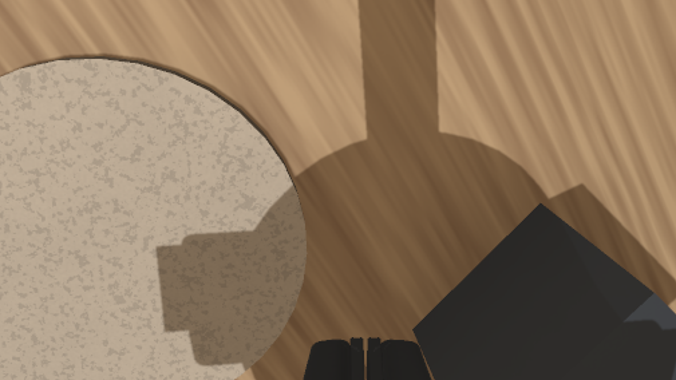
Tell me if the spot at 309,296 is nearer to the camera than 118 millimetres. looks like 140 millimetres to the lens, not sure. No.
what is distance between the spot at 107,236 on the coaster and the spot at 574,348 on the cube 100 millimetres.
